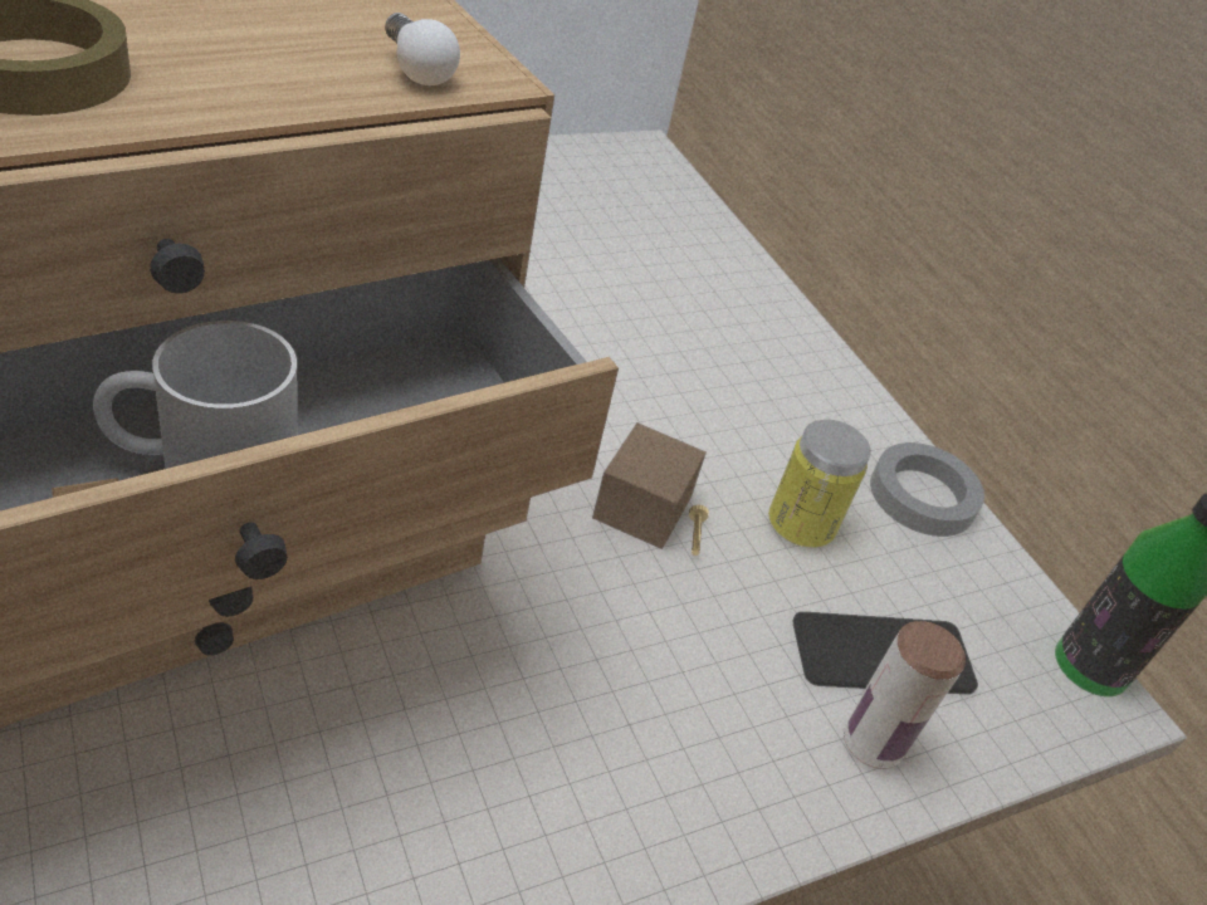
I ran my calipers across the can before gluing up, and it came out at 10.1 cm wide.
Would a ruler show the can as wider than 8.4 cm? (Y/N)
Y

